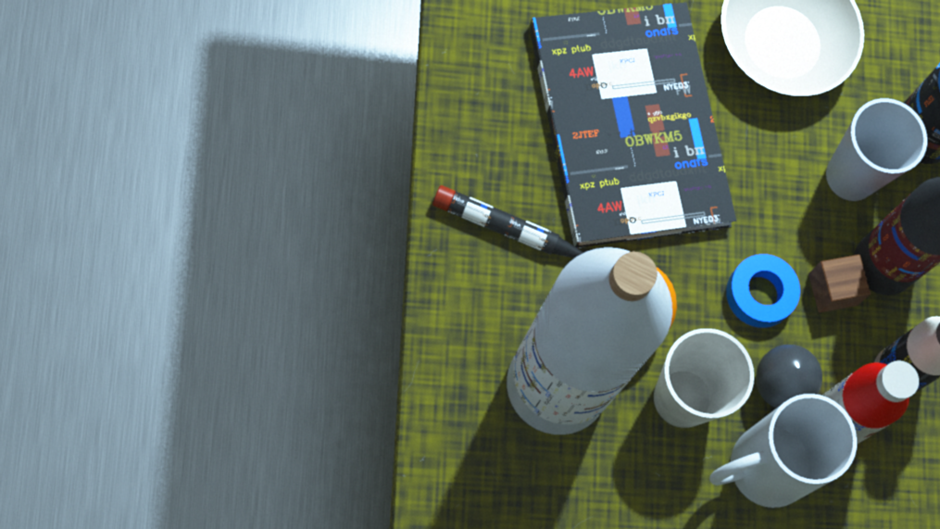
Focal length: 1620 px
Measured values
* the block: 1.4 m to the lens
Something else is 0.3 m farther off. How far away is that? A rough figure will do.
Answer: That comes to 1.7 m.
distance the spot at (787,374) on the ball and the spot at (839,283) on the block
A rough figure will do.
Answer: I get 0.1 m.
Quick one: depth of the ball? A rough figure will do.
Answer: The depth is 1.4 m.
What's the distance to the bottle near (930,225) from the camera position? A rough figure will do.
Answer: 1.3 m.
